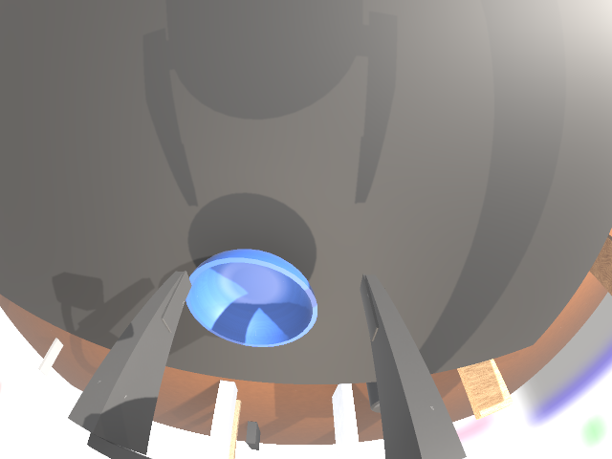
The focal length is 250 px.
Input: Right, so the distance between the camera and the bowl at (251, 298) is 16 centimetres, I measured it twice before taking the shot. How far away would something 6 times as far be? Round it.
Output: 96 centimetres.
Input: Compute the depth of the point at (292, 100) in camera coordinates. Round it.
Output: Around 10 centimetres.
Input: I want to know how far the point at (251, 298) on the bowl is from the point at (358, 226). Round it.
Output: Around 9 centimetres.
